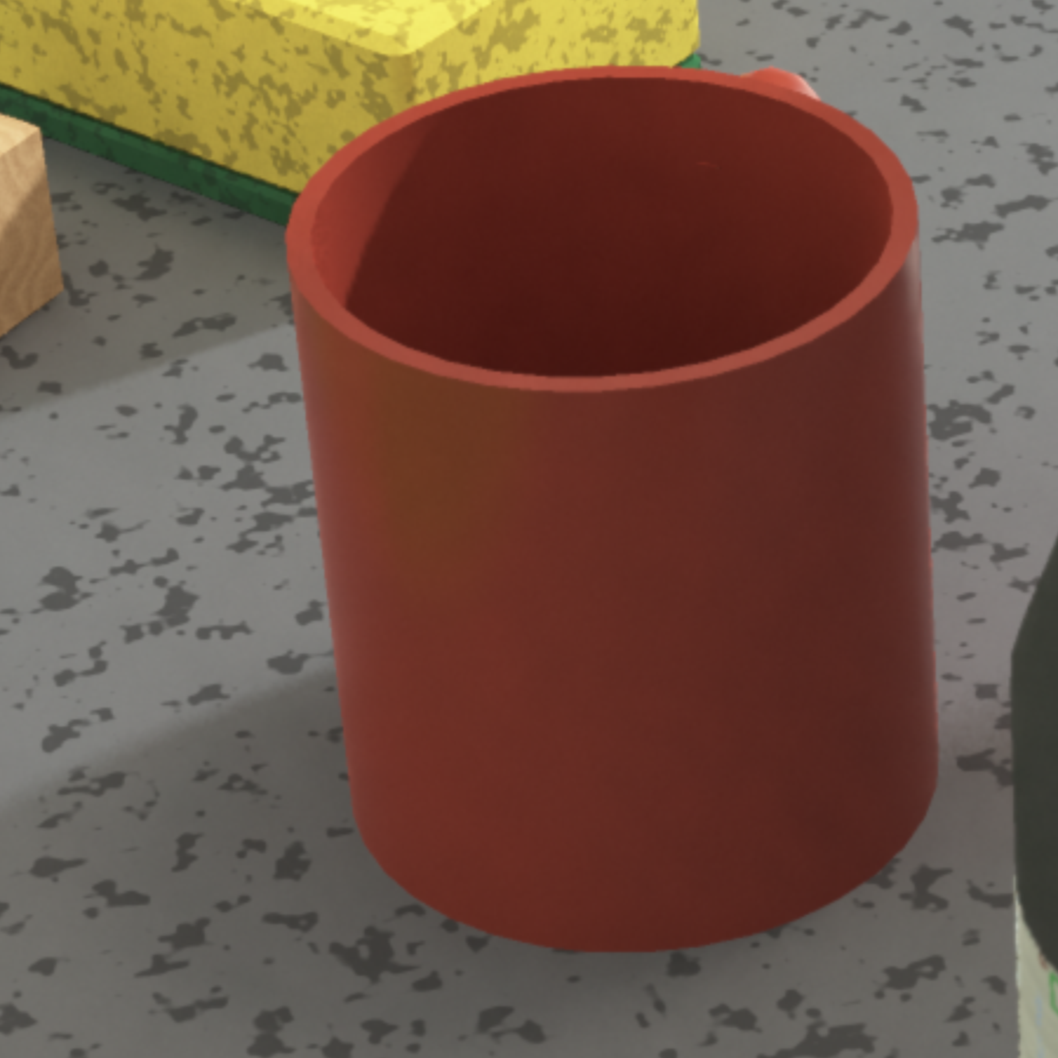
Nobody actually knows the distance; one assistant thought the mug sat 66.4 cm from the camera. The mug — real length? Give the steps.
Depth ≈ 68.3 cm
Endpoints: (595, 66), (631, 949)
Size in the image = √((631 − 595)² + (949 − 66)²) = 884 px
Focal length ≈ 5460 px
True size = depth × size in the image ÷ focal length = 68.3 × 884 ÷ 5460 = 11.1 cm
